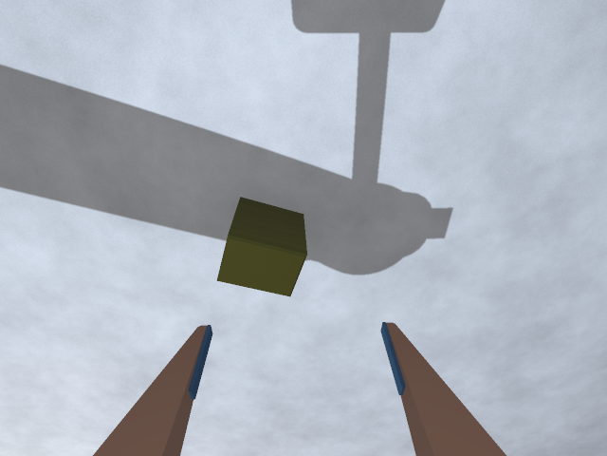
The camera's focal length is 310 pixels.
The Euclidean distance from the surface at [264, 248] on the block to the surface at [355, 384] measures 23.8 centimeters.
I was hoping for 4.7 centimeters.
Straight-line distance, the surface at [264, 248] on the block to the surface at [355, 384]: 23.8 centimeters.
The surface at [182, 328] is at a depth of 28.9 centimeters.
